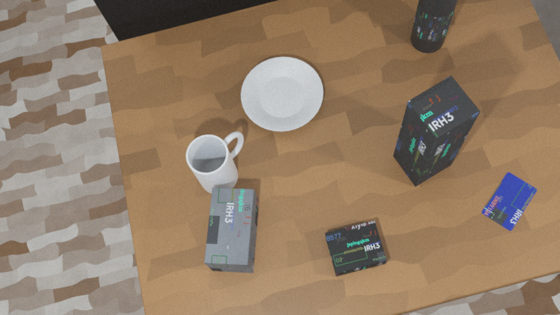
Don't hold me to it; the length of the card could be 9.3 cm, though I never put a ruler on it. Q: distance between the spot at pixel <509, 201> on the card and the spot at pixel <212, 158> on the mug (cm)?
49.6 centimetres

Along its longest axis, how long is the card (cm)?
8.5 centimetres

